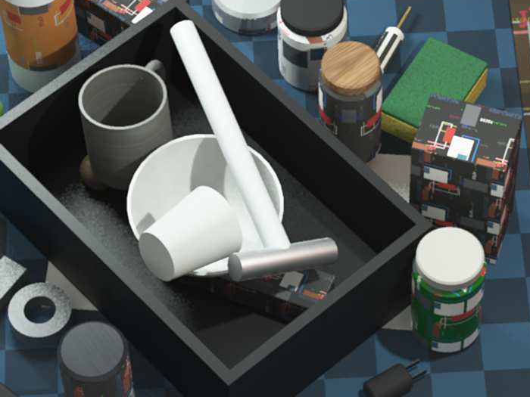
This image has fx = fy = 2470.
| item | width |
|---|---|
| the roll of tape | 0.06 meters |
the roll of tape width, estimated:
0.06 meters
